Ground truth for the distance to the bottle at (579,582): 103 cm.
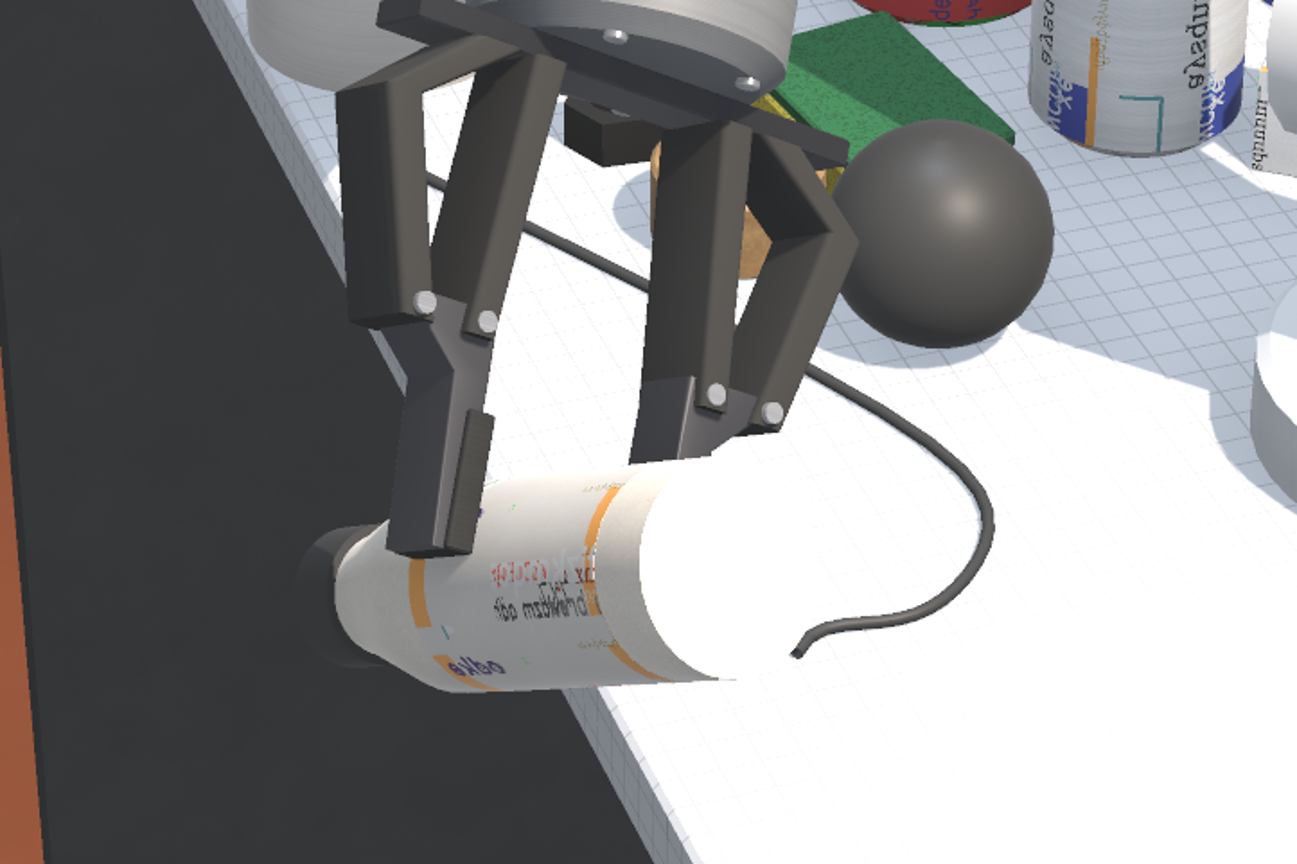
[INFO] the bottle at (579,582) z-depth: 103 cm
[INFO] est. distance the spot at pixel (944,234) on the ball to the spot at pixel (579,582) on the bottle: 60.8 cm
